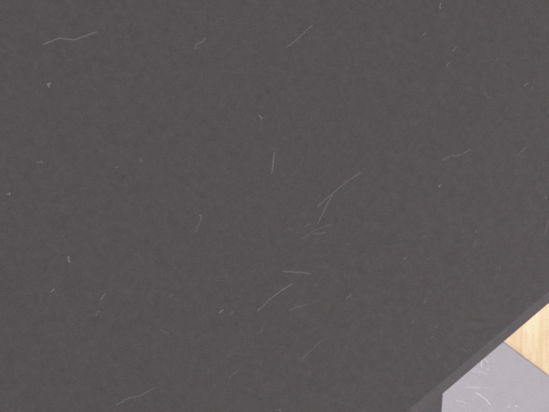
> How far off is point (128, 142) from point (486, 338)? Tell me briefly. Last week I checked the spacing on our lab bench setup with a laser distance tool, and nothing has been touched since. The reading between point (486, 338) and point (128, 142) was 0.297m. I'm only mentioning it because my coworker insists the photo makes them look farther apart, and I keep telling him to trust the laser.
According to the information above, 0.297m.
